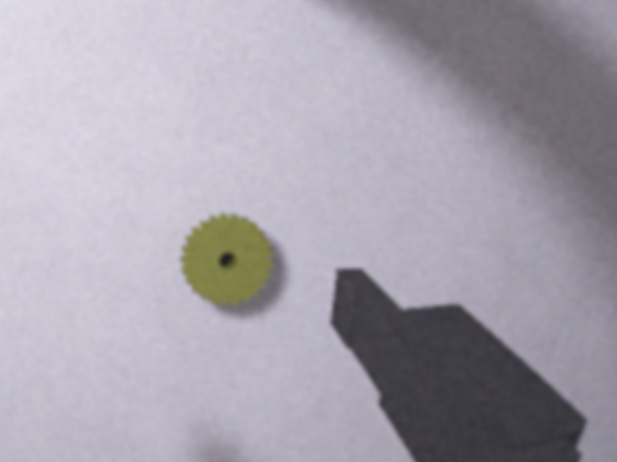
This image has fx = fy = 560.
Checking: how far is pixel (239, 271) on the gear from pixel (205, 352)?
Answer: Approx. 49 mm.
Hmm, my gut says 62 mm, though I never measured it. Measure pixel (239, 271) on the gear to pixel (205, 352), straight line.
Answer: Approx. 49 mm.
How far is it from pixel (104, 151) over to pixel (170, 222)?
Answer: Approx. 48 mm.
